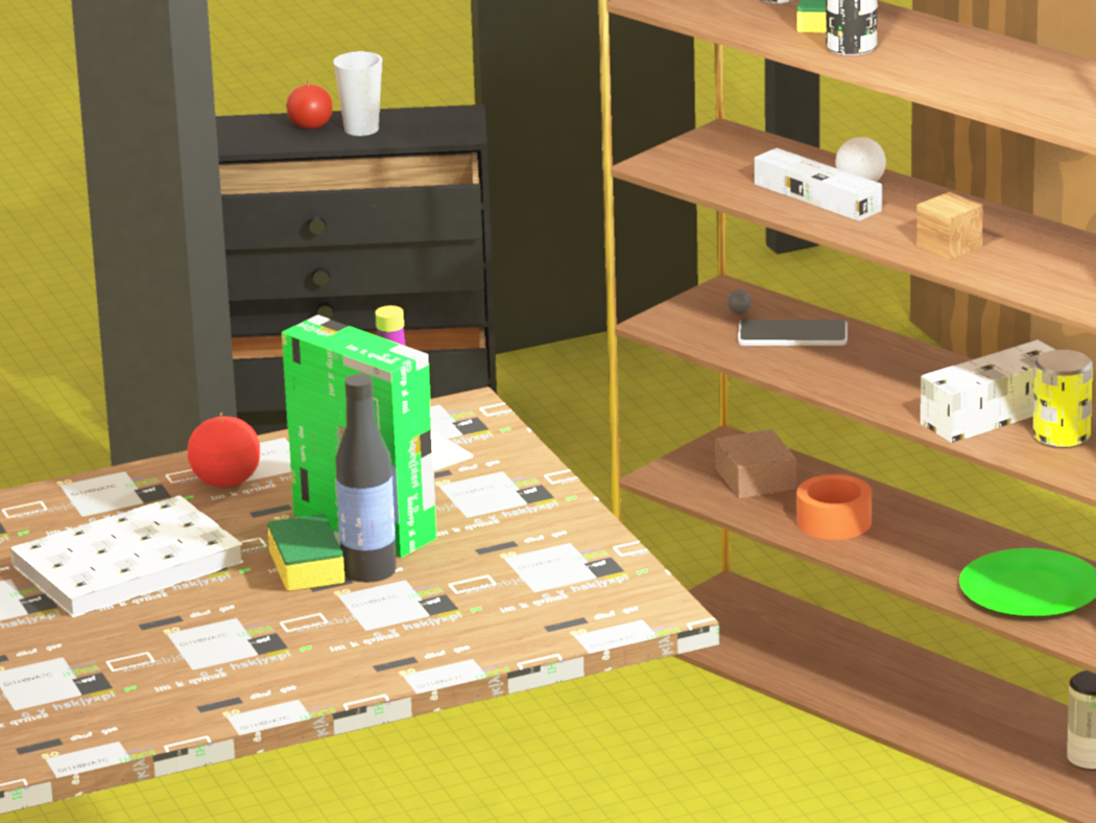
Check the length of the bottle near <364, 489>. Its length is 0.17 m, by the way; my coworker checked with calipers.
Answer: 0.17 m end to end.
